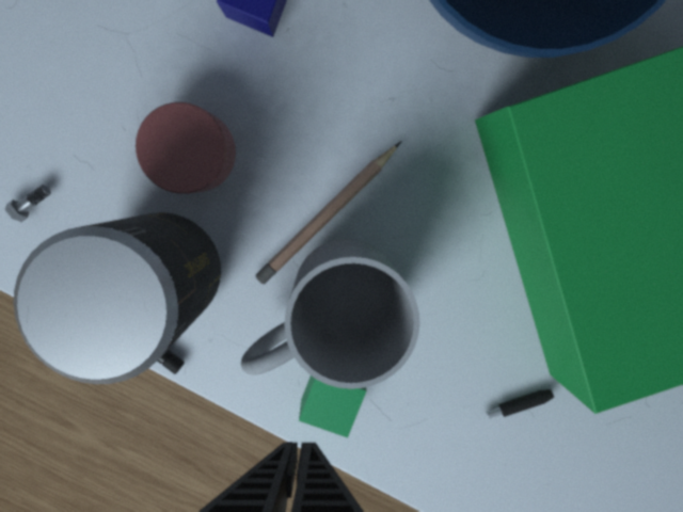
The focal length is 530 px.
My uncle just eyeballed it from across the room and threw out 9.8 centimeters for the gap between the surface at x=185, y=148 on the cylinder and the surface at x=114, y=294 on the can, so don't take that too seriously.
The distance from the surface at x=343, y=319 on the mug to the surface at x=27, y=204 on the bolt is 21.1 centimeters.
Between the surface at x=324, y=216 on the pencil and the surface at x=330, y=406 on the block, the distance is 11.9 centimeters.
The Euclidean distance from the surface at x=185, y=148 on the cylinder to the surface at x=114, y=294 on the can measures 10.3 centimeters.
